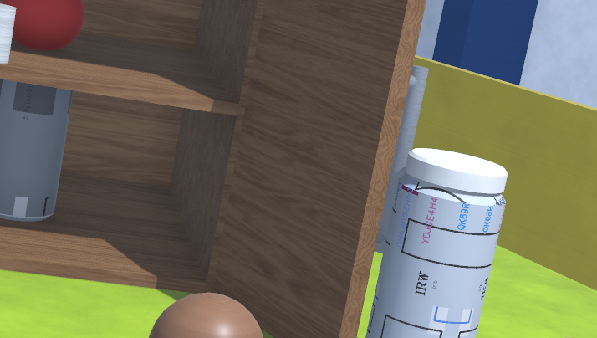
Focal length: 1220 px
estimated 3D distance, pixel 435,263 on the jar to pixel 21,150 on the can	37.8 centimeters
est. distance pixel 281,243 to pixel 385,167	11.3 centimeters
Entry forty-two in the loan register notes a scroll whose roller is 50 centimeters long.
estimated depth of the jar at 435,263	74.3 centimeters
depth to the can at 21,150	96 centimeters
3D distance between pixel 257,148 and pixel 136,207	26 centimeters
